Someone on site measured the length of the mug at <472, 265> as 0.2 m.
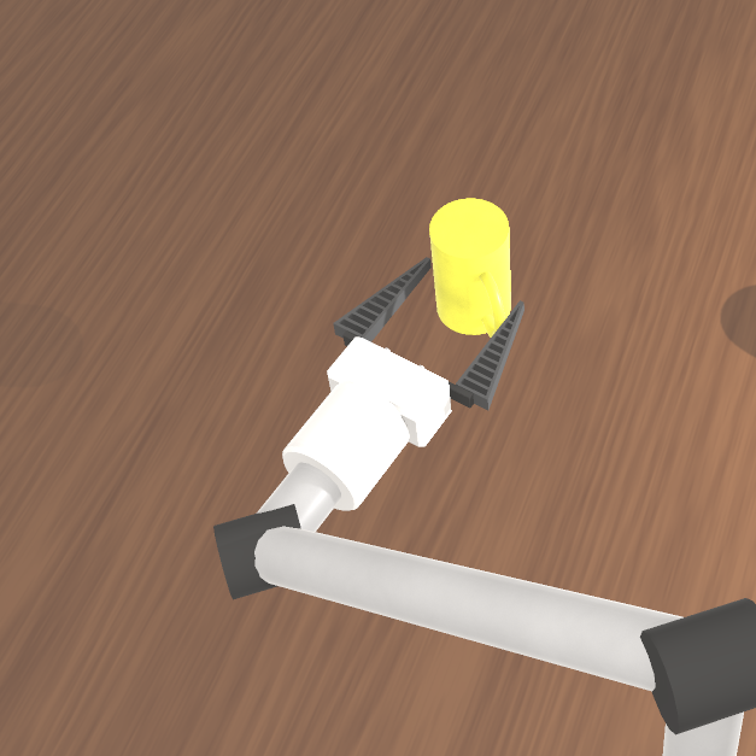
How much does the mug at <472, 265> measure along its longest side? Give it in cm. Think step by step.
Physical size ≈ 20.0 cm (from the question)
There's nothing to calculate: the length is 20.0 cm.
